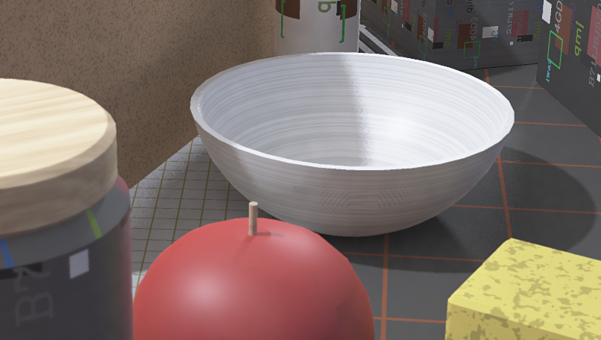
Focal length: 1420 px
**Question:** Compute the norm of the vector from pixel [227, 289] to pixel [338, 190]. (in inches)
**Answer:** Around 5.5 inches.

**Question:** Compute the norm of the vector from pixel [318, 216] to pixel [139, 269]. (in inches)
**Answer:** Around 2.9 inches.

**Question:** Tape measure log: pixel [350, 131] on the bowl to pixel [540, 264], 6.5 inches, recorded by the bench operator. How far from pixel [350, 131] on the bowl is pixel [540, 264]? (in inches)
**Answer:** 6.5 inches.

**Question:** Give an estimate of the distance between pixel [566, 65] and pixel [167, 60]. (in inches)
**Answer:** Around 8.5 inches.

